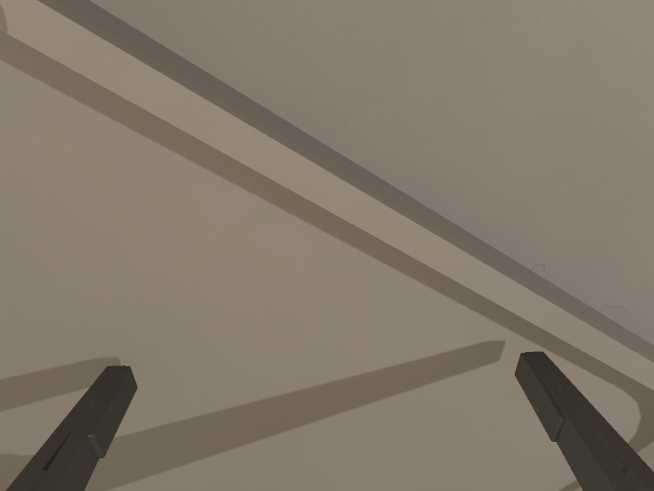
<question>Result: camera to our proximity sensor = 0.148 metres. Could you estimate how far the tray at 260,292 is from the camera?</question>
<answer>~0.094 metres</answer>
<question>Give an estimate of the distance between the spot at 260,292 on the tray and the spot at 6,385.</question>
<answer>~0.075 metres</answer>
